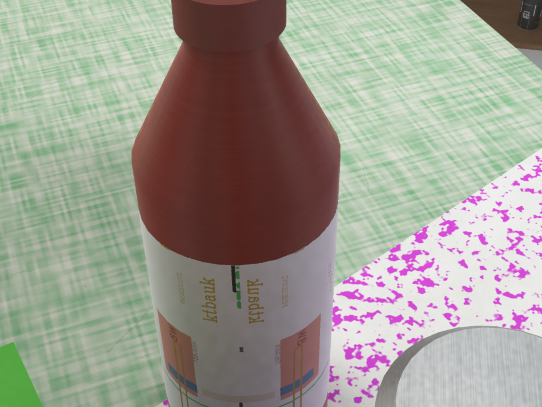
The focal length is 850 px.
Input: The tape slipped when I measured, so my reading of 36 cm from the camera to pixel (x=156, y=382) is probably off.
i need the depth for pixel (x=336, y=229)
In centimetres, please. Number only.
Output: 26.7
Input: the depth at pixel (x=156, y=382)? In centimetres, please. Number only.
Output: 34.4
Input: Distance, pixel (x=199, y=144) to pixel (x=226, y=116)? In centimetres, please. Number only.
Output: 1.1
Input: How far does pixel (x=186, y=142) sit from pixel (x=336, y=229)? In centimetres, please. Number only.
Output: 6.3
